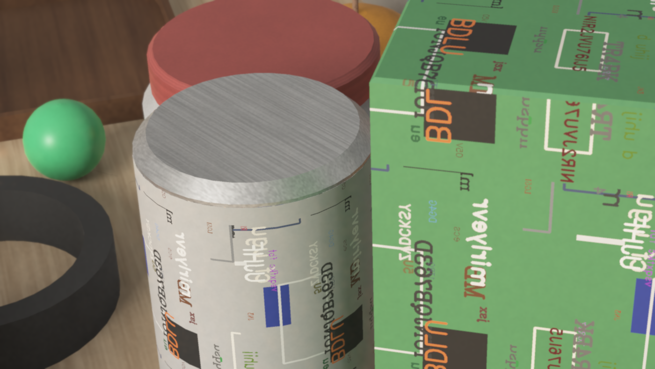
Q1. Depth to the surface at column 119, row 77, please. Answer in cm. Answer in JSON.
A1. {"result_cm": 65.4}

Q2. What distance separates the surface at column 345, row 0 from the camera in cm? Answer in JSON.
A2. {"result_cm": 72.2}

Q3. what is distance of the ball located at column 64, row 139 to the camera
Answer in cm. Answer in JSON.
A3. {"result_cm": 56.4}

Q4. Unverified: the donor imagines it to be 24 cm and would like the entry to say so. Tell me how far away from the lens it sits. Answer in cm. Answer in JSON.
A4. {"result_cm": 56.4}

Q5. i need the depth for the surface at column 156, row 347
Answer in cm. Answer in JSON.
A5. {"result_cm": 49.3}

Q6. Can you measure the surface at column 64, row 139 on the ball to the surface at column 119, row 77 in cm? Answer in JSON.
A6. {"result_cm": 9.5}

